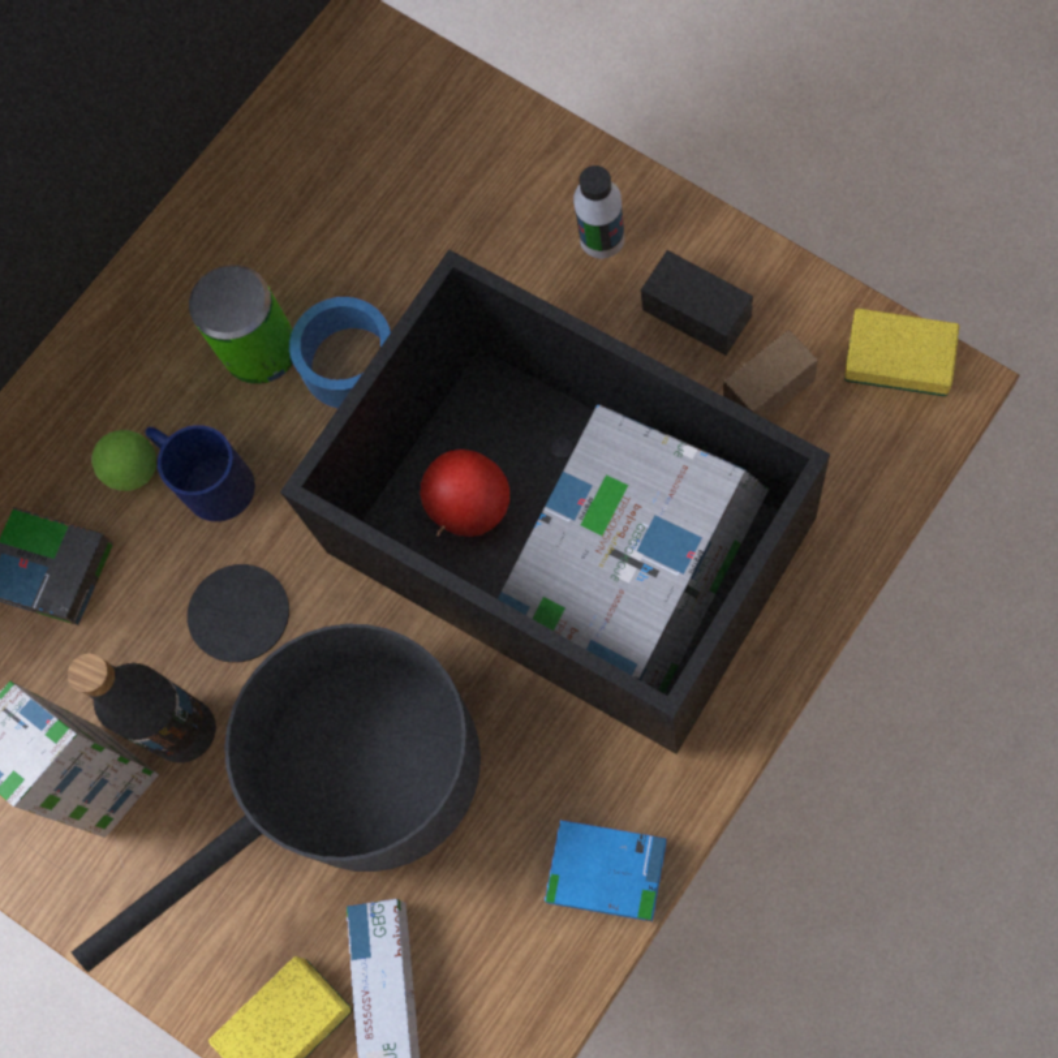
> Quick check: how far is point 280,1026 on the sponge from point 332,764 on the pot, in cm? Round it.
23cm.
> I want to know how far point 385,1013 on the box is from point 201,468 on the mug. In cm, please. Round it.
54cm.
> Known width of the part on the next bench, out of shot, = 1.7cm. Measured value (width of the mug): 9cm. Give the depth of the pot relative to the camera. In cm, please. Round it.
138cm.
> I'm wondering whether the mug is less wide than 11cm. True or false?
True.
